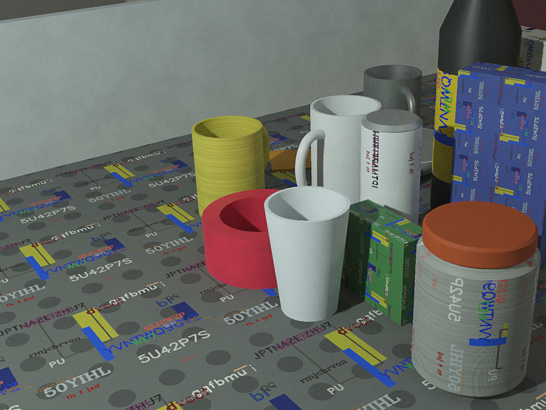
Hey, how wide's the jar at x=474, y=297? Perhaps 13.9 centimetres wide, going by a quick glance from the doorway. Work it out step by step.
Depth ≈ 50.4 cm
Edge pixels: (414, 296), (534, 302)
Apparent size = √((534 - 414)² + (302 - 296)²) = 120 px
Focal length ≈ 750 px
Physical size = depth × apparent size / focal length = 50.4 × 120 / 750 = 8.1 cm
